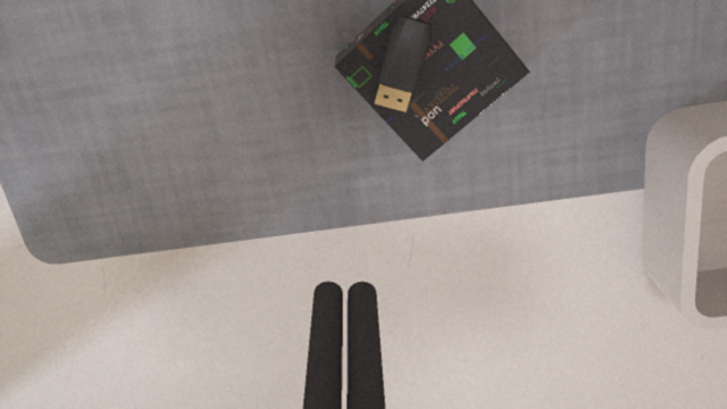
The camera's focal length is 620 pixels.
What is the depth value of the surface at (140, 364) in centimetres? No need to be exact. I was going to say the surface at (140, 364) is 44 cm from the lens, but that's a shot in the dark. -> approximately 37 cm
